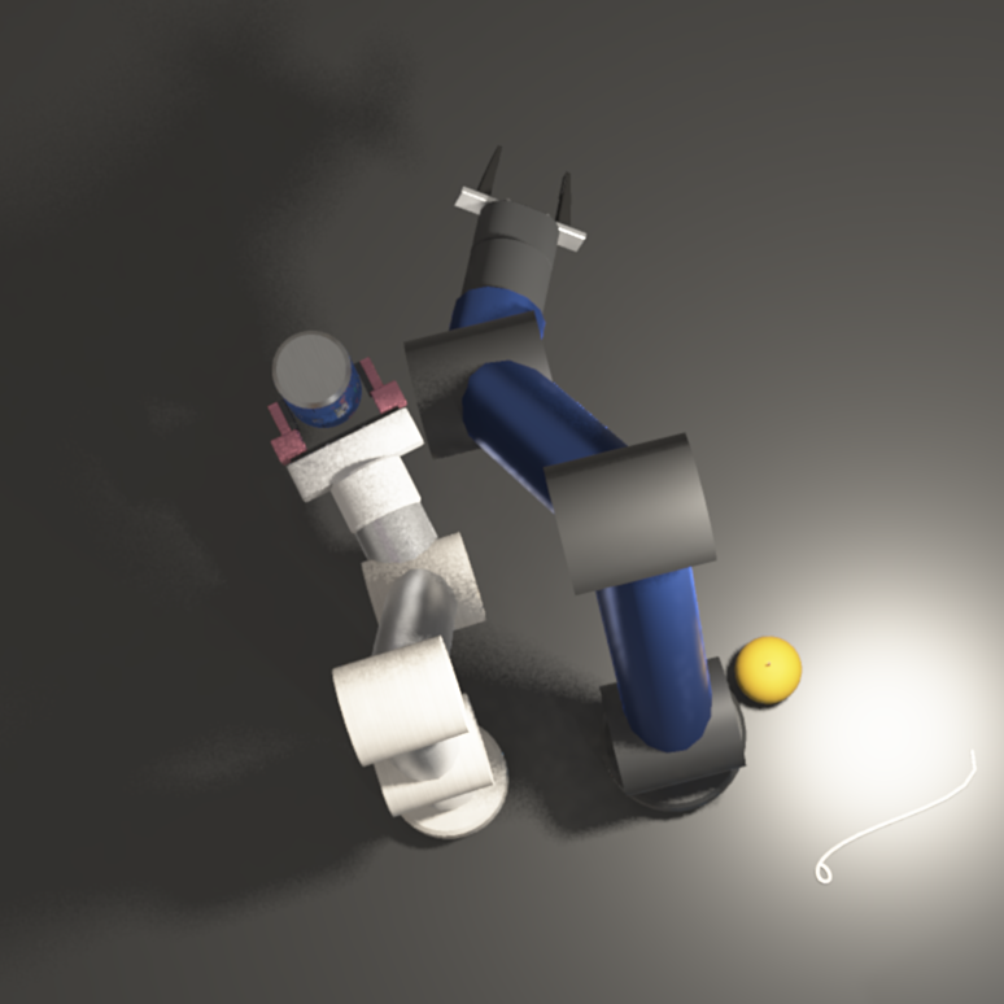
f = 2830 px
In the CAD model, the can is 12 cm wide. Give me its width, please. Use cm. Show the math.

Actual size ≈ 12.0 cm, as given
Answer: 12.0 cm
